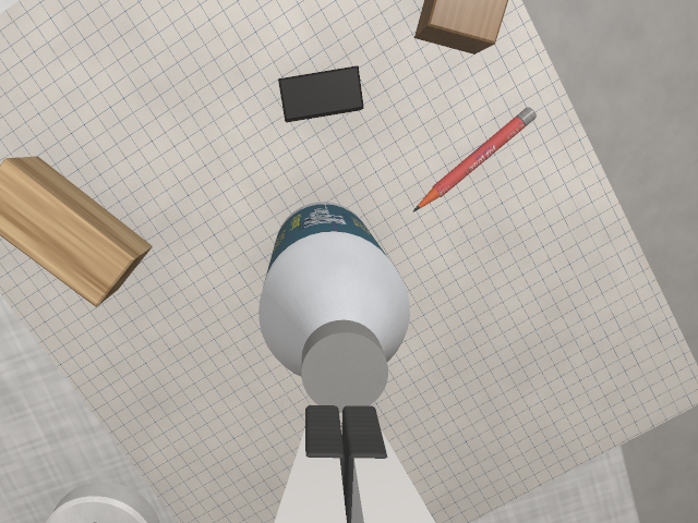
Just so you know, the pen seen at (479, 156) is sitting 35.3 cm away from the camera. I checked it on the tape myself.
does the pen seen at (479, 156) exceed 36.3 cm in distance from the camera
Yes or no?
no
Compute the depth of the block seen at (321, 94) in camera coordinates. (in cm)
32
